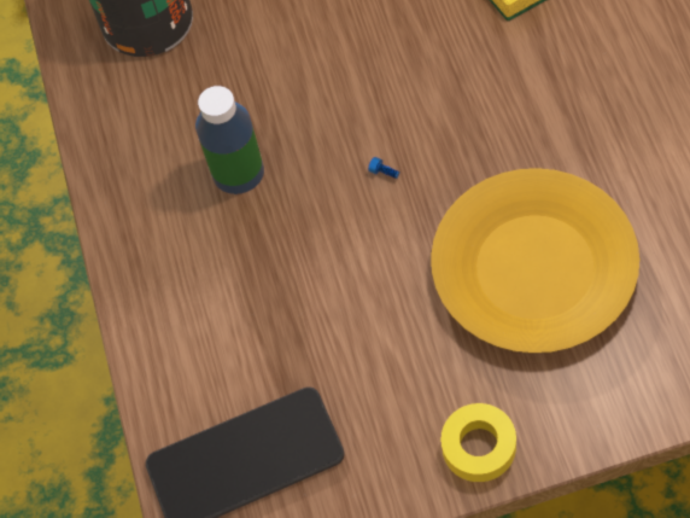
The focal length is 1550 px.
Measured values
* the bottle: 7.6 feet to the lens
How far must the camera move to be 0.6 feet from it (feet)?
7
